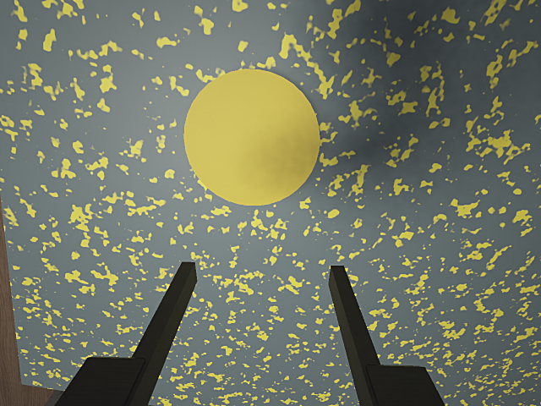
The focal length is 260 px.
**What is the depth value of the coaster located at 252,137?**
It's roughly 201mm from the lens.

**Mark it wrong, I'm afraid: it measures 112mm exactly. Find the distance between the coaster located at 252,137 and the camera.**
112mm.

